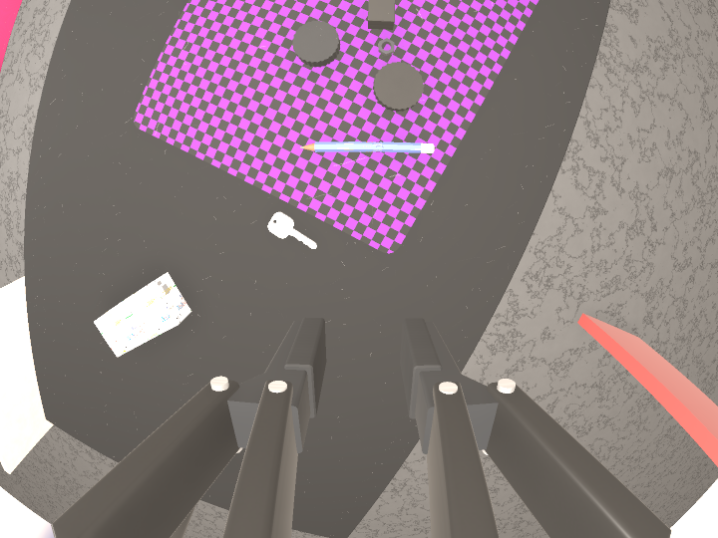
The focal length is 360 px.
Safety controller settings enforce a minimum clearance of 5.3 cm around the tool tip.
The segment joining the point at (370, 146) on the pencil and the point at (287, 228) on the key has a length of 12.5 cm.
